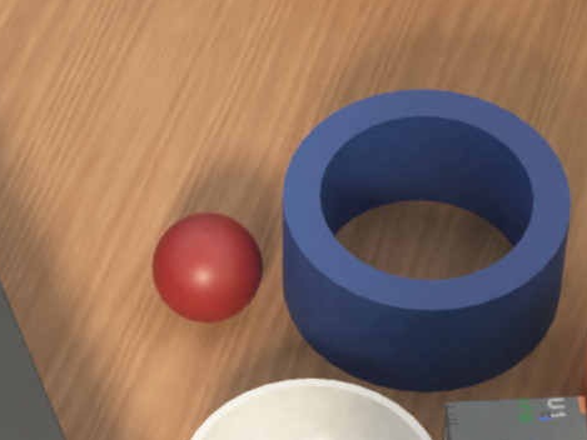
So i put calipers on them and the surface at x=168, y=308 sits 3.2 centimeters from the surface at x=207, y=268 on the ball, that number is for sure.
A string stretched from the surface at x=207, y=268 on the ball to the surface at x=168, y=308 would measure 3.2 centimeters.
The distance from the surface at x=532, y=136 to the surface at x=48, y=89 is 16 centimeters.
